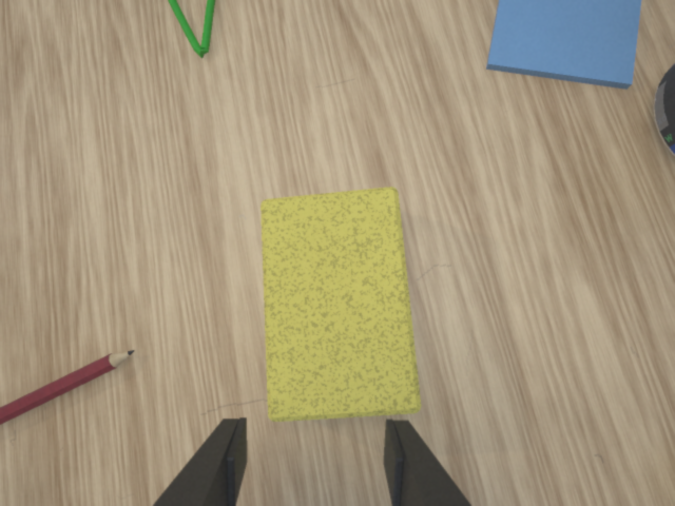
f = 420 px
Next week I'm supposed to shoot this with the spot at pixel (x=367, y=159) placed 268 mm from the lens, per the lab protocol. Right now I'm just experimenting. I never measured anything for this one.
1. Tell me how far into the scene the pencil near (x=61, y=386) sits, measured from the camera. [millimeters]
198 mm.
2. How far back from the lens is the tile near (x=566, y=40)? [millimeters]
214 mm.
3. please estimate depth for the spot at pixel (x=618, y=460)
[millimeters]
178 mm.
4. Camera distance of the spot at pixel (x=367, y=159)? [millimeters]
216 mm.
